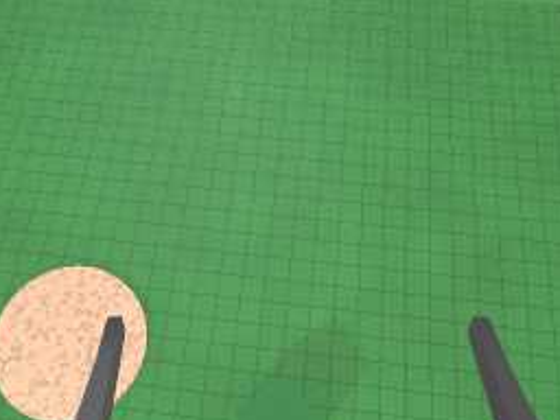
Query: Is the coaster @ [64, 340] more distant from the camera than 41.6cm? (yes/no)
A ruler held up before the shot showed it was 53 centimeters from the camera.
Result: yes
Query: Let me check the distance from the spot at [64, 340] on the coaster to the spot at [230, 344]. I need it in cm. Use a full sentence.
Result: In the real scene, the spot at [64, 340] on the coaster and the spot at [230, 344] are separated by 15.1cm, point to point.
